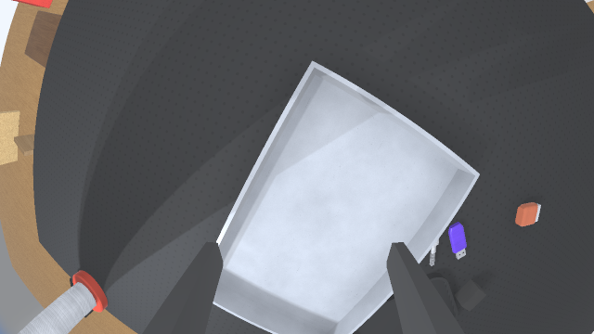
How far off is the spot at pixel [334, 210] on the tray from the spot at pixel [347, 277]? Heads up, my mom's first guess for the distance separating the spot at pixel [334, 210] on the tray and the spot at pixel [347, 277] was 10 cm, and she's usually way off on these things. Around 8.4 cm
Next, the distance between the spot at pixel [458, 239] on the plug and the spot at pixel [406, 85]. Around 17.4 cm
